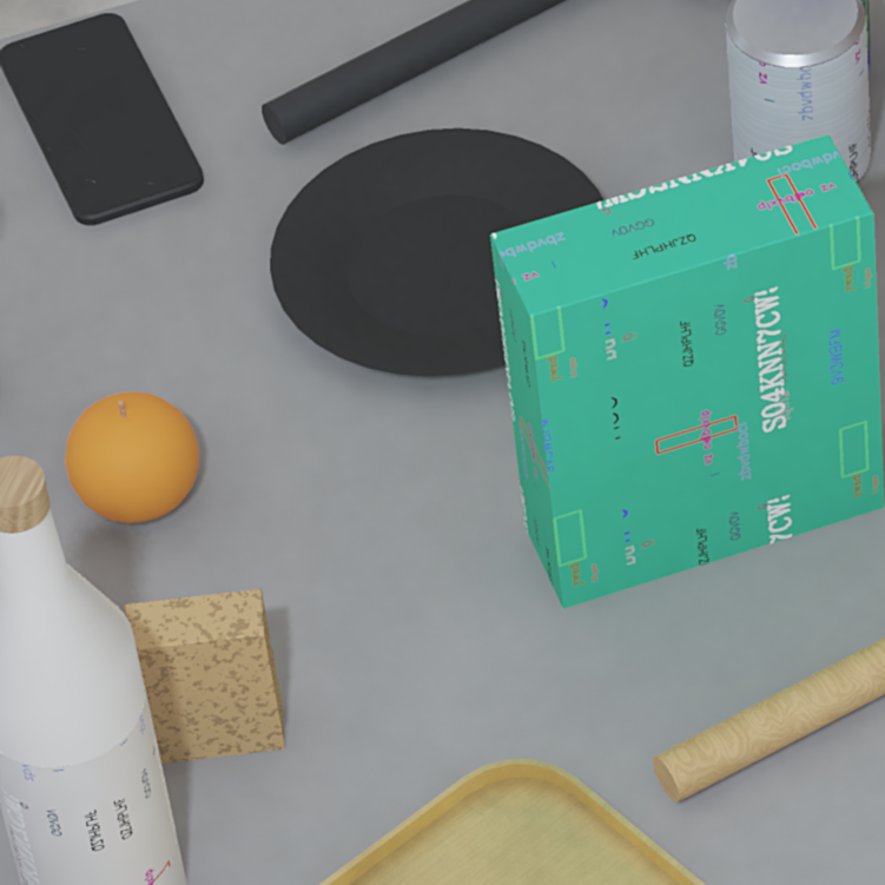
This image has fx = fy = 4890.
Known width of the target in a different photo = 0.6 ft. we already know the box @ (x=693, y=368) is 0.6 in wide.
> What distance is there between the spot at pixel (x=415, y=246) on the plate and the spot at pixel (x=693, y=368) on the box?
1 ft
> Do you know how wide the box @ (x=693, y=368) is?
About 0.6 ft, going by the photo. Is 0.6 in a typo?
